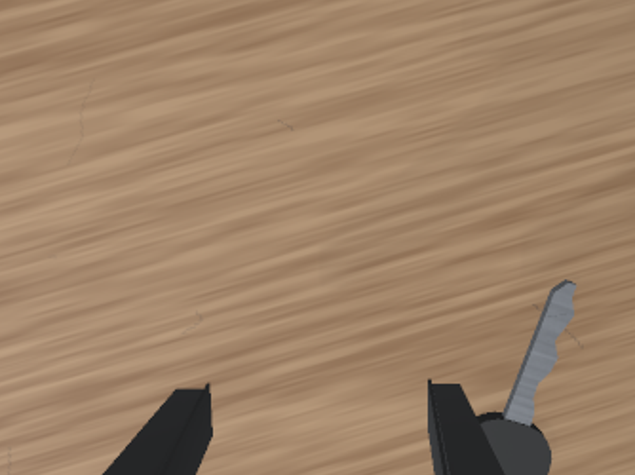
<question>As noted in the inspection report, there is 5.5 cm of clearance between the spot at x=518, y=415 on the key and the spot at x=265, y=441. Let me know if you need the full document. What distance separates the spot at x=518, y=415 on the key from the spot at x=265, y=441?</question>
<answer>5.5 cm</answer>
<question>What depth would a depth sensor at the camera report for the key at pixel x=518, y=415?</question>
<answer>14.9 cm</answer>
